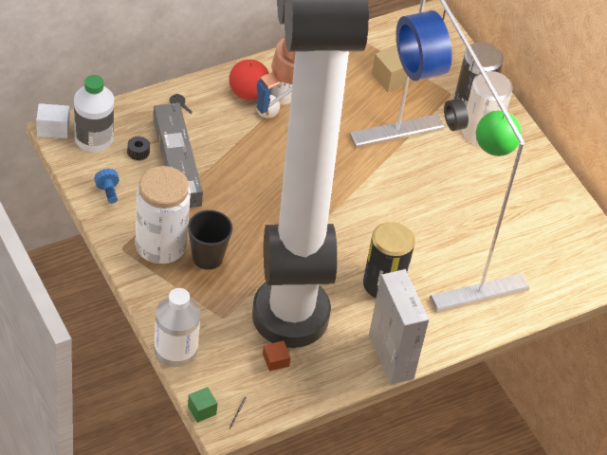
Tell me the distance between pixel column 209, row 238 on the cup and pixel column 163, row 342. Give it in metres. 0.24 meters
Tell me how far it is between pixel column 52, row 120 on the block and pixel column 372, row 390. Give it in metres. 0.69 meters
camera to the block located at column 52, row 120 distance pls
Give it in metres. 2.88 meters
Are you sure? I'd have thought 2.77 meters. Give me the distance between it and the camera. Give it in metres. 2.88 meters
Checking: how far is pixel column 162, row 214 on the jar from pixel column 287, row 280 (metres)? 0.23 meters
